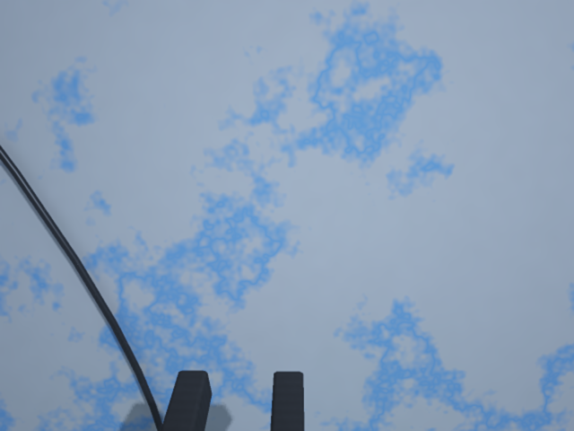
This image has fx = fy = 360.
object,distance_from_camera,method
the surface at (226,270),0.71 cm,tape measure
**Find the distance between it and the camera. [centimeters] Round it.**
It looks closer to 15 cm, so I'd double-check that 0.71 cm.

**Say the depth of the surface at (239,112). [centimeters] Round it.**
around 14 cm

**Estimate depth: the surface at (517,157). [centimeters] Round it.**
around 14 cm

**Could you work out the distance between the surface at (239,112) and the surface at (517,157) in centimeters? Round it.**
around 11 cm

